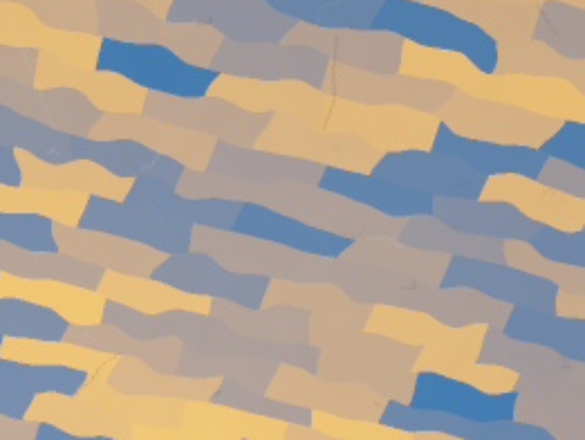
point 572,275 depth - 358 millimetres
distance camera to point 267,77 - 323 millimetres
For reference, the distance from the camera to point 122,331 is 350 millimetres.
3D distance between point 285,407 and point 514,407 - 64 millimetres
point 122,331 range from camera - 350 millimetres
